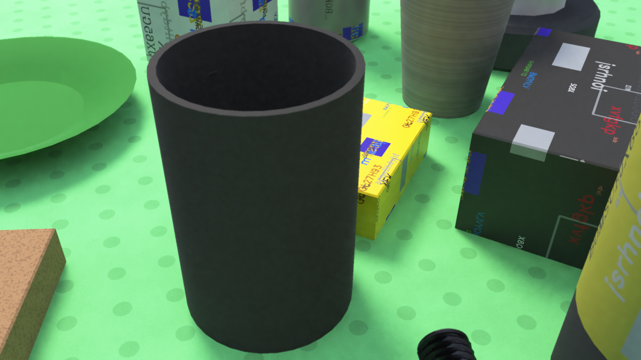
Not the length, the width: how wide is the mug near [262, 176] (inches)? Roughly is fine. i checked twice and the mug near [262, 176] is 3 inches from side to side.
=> From what you told me, 3 inches.
